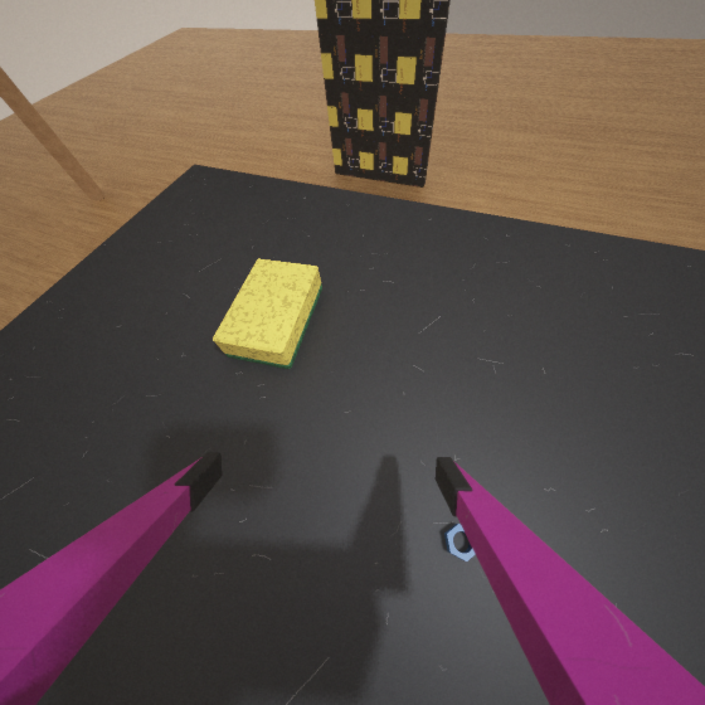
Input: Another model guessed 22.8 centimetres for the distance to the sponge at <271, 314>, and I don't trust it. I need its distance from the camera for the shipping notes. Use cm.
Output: 24.1 centimeters
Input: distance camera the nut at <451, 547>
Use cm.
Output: 17 centimeters
